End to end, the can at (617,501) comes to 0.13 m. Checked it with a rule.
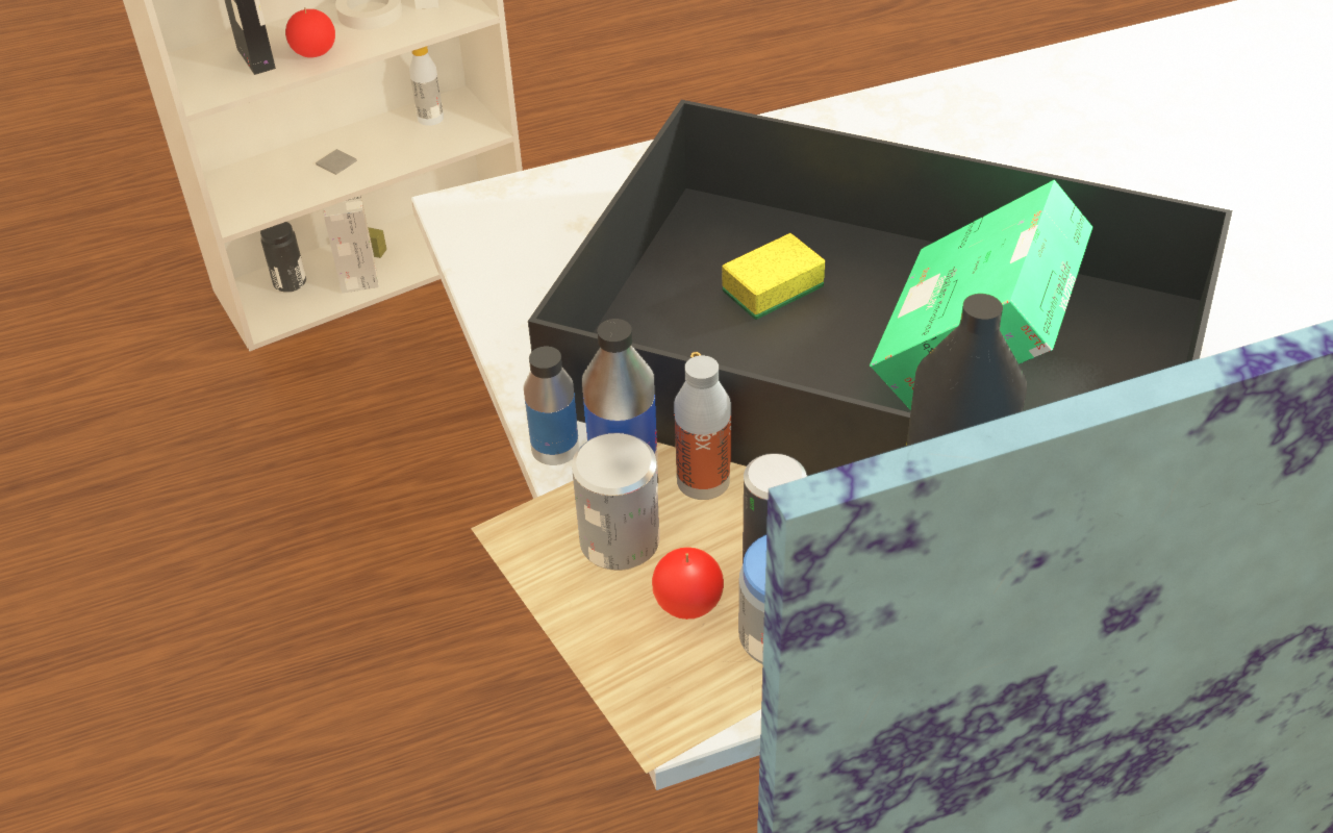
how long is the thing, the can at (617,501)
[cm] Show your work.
Physical size ≈ 13.0 cm (your figure)
Answer: 13.0 cm
